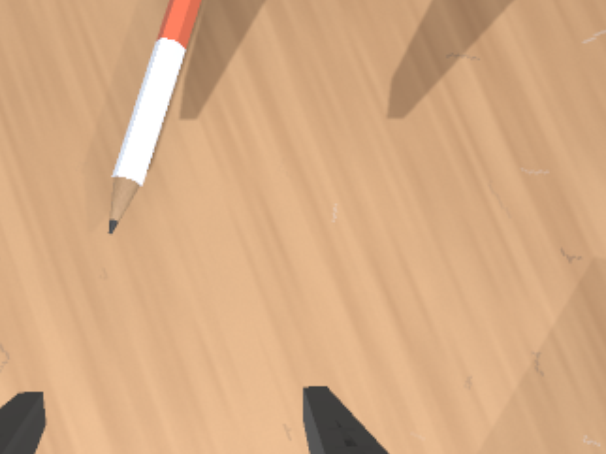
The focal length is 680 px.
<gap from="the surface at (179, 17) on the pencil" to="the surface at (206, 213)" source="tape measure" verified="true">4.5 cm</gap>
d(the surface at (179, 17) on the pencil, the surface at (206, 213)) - 4.5 cm
